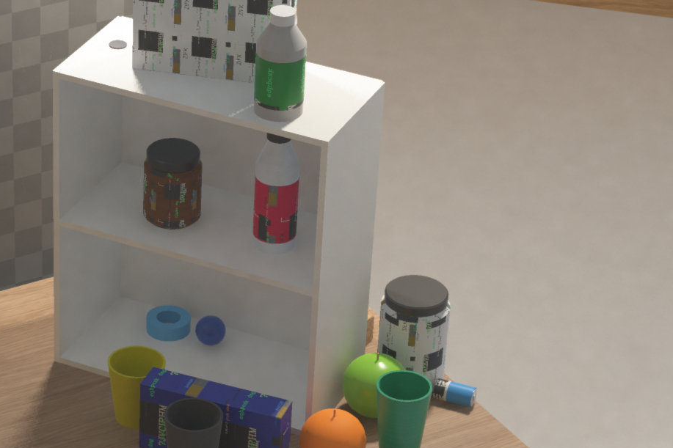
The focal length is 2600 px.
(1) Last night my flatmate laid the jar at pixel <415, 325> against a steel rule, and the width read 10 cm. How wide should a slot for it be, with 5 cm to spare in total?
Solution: That would be 15 cm.
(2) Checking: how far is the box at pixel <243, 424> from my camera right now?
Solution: 364 cm from the camera.
